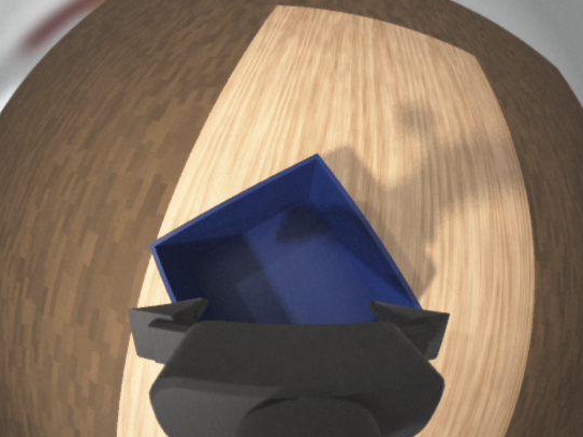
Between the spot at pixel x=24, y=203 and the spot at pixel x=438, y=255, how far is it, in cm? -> 213.2 centimetres
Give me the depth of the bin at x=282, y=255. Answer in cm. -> 23.2 centimetres
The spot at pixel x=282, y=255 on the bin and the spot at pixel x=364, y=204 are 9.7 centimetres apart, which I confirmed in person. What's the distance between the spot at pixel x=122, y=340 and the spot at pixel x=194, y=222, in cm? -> 95.9 centimetres
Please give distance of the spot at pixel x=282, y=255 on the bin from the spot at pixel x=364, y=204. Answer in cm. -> 9.7 centimetres
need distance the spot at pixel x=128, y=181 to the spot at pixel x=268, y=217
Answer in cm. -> 105.7 centimetres
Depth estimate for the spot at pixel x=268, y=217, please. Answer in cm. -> 22.9 centimetres
